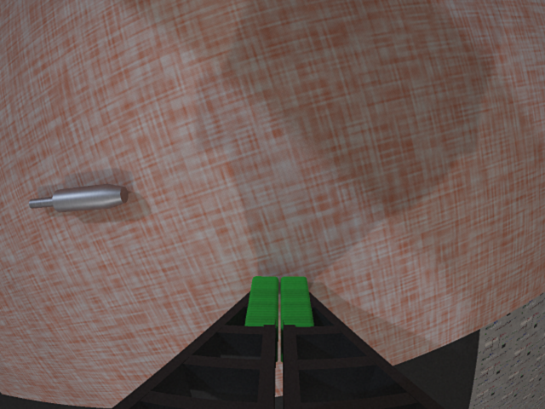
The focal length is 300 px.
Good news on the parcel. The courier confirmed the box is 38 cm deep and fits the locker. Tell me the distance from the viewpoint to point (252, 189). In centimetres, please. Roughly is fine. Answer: 10 cm
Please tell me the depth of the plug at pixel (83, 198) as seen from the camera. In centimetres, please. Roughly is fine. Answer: 9 cm
